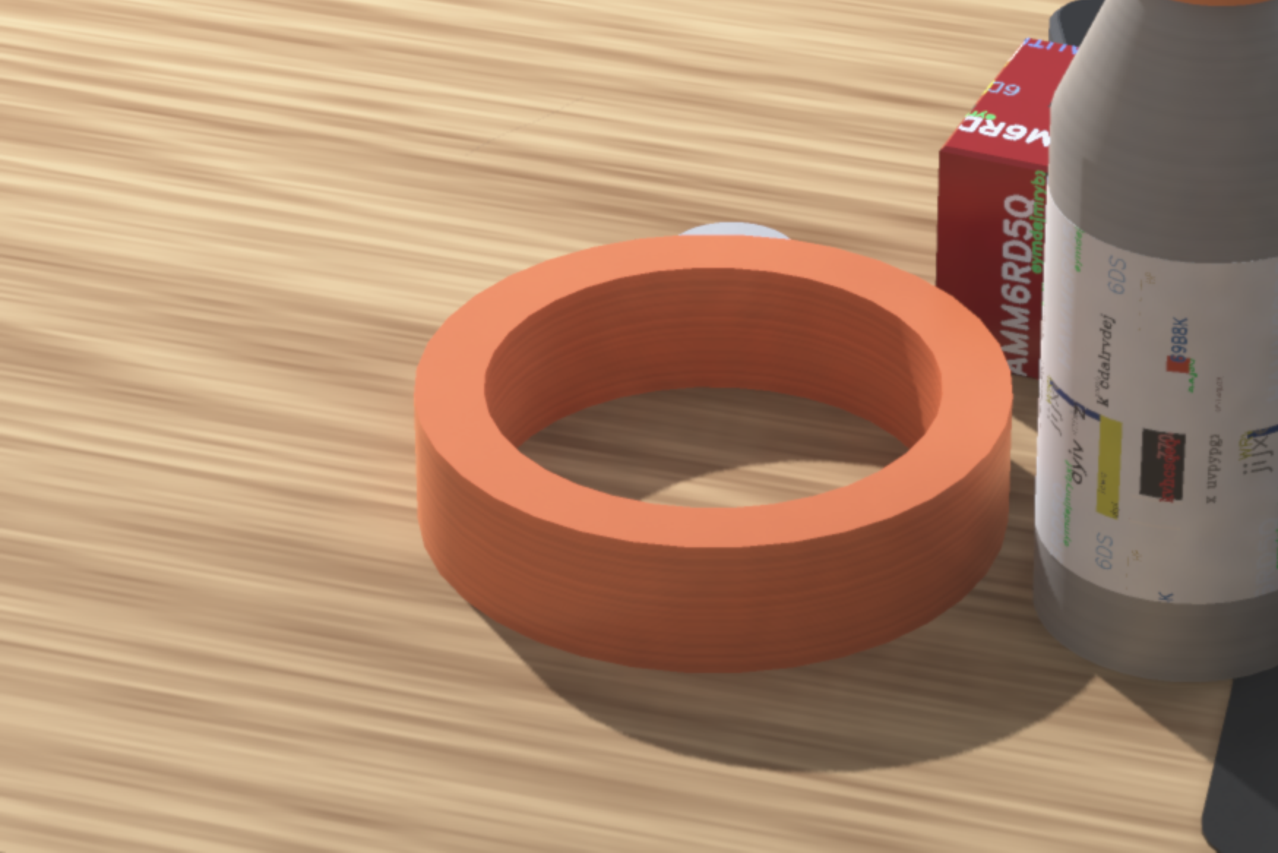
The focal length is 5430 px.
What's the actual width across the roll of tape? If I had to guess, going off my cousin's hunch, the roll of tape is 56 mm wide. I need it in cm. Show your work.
Depth ≈ 88.8 cm
Edge pixels: (416, 453), (1009, 453)
Apparent span = 1009 − 416 = 593 px
Physical span = depth × apparent span ÷ focal length = 88.8 × 593 ÷ 5430 = 9.7 cm
